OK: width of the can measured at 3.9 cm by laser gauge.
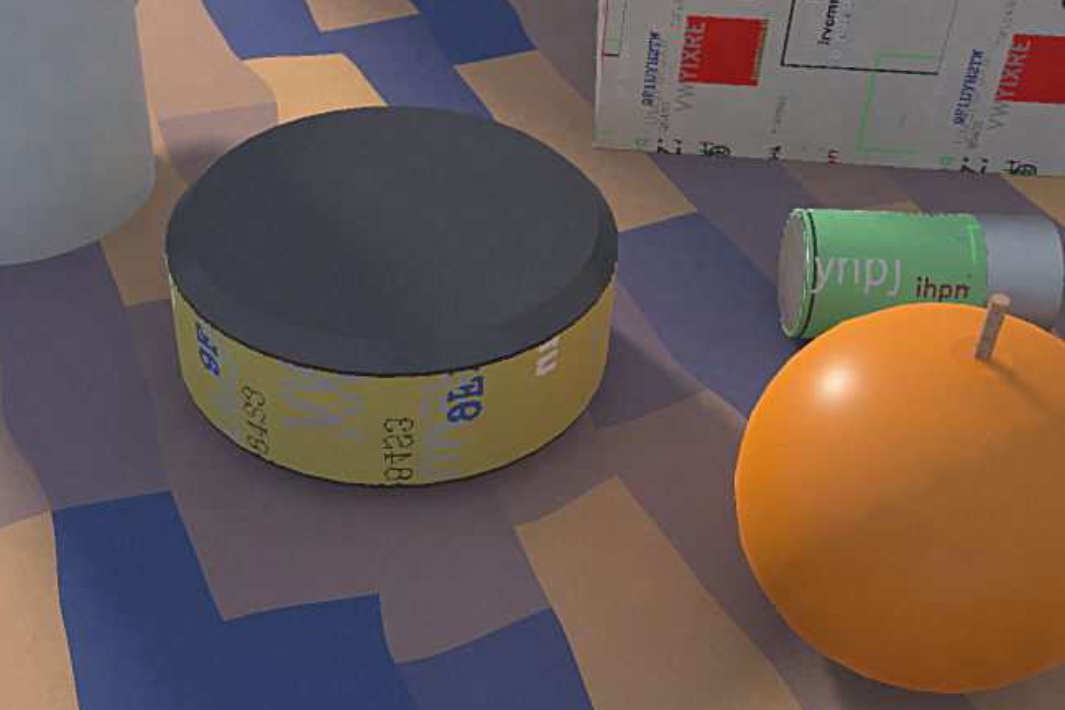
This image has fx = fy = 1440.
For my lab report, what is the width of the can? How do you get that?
Real size ≈ 3.9 cm (from the question)
So the width is 3.9 cm.
